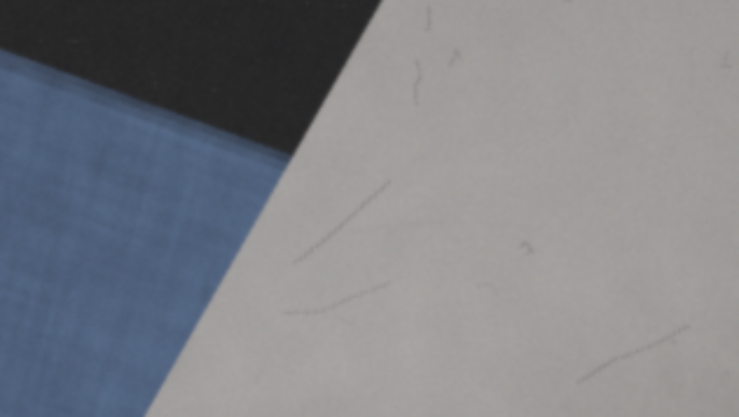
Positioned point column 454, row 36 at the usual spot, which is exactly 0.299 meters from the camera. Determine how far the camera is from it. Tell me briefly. Point column 454, row 36 has a depth from the camera of 0.299 meters.
